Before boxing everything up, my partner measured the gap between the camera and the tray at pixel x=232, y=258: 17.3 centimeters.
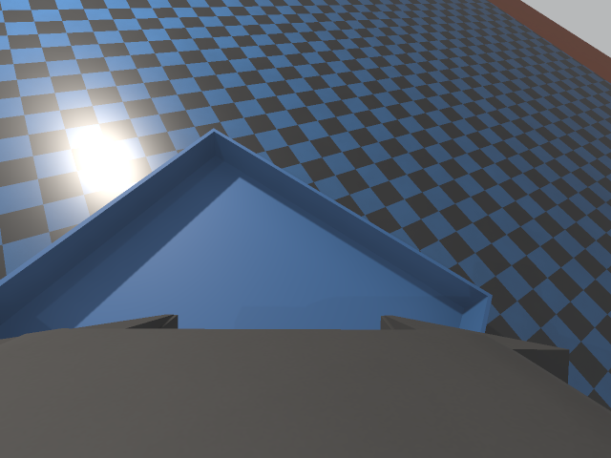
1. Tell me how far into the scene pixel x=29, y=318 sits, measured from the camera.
13.7 centimeters.
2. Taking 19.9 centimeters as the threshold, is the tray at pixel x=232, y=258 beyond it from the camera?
No.
